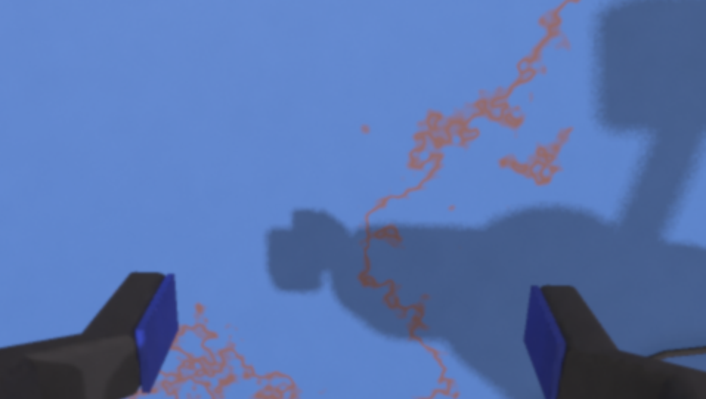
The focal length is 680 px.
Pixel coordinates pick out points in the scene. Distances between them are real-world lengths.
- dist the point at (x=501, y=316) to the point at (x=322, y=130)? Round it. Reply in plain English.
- Looks like 10 cm.
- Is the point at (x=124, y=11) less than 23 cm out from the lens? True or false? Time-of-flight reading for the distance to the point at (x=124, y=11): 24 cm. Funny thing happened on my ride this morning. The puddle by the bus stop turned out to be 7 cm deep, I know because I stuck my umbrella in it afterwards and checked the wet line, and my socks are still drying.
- False.
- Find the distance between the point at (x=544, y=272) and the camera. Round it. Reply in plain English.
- 27 cm from the camera.
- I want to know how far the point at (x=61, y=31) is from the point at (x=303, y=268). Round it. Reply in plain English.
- 13 cm
